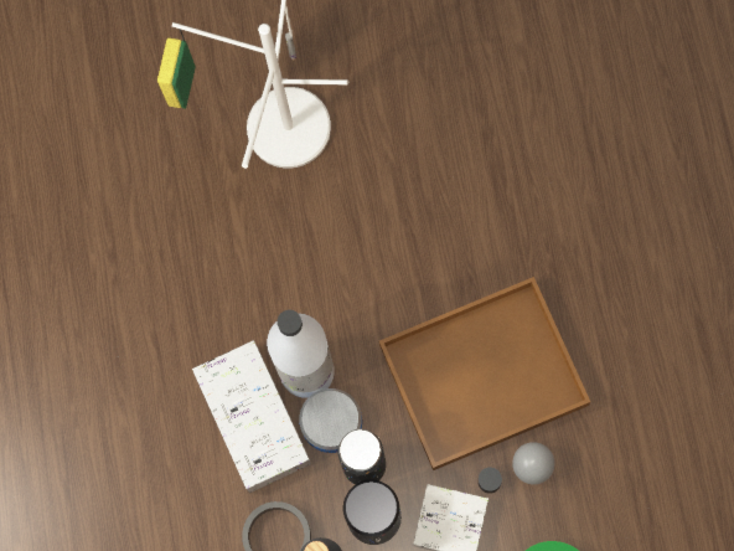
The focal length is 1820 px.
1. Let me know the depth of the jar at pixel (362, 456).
2.36 m
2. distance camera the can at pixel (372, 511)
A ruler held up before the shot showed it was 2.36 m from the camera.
2.36 m
